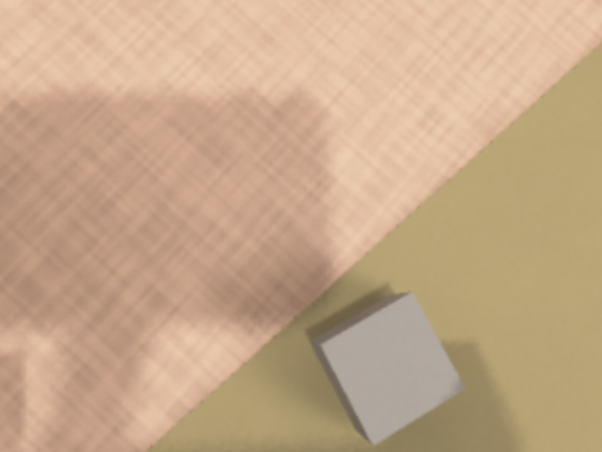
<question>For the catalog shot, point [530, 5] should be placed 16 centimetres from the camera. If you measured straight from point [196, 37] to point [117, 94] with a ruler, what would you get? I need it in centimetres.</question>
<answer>2.2 centimetres.</answer>
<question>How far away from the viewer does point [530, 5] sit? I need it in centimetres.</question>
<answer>18.8 centimetres.</answer>
